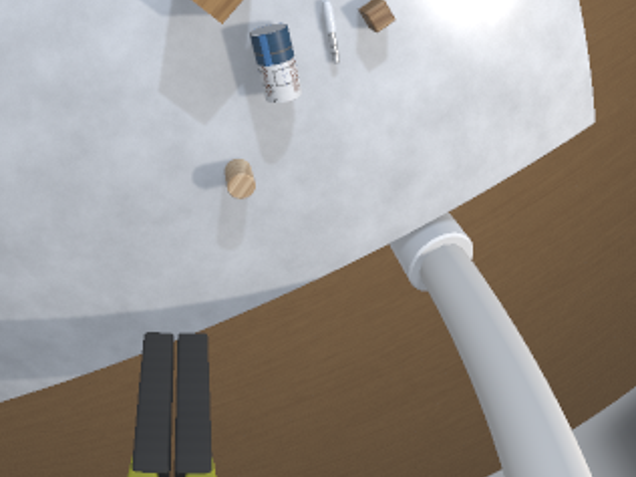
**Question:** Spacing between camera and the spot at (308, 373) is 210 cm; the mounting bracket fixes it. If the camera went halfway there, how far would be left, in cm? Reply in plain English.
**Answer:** That would be 105 cm.

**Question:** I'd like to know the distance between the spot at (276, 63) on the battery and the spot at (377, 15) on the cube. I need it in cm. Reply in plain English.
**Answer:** The spot at (276, 63) on the battery and the spot at (377, 15) on the cube are 9.7 cm apart.

